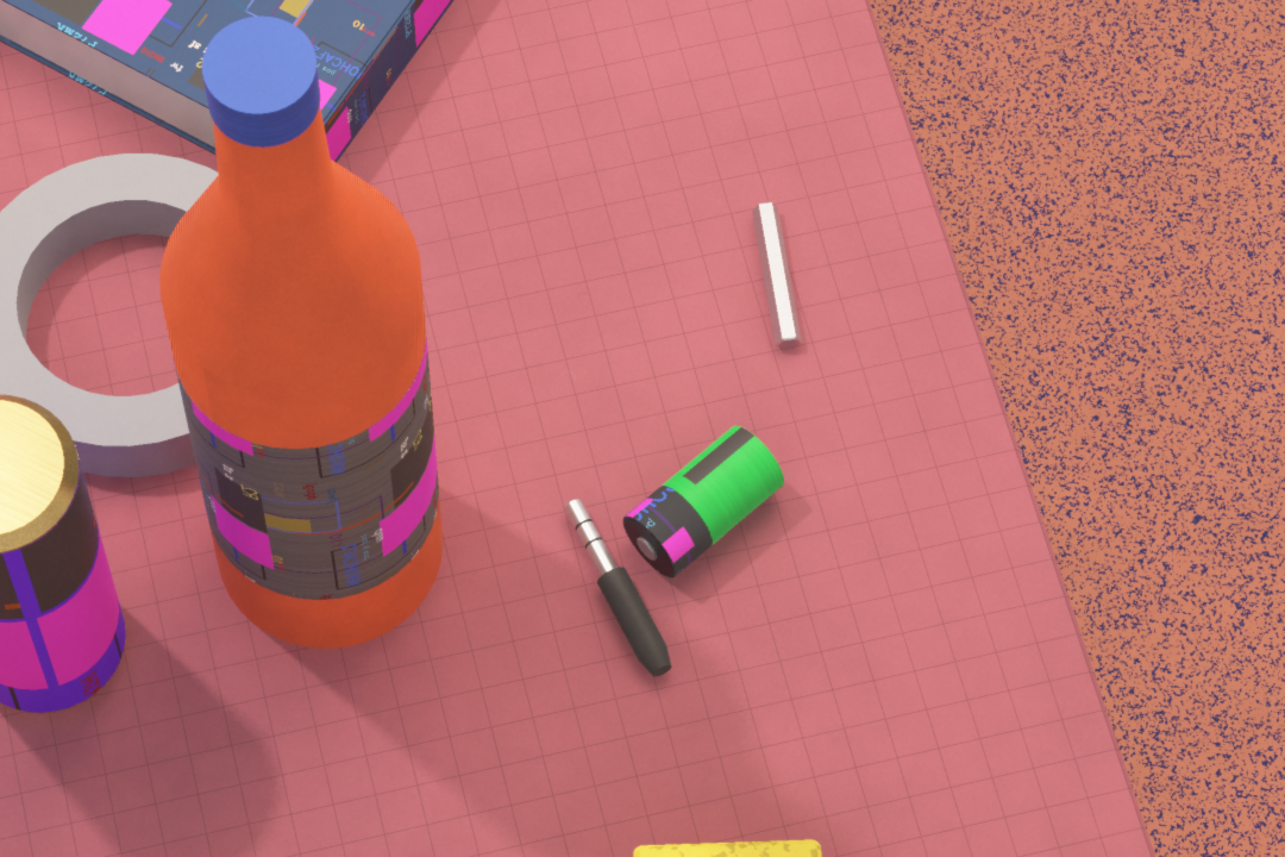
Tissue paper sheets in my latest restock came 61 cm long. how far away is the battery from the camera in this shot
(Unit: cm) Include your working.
Real span ≈ 2.6 cm
Endpoints: (679, 472), (729, 531)
Span in pixels = √((729 − 679)² + (531 − 472)²) = 77 px
Focal length ≈ 3670 px
Distance from the camera = focal length × real span / span in pixels = 3670 × 2.6 / 77 = 123.9 cm
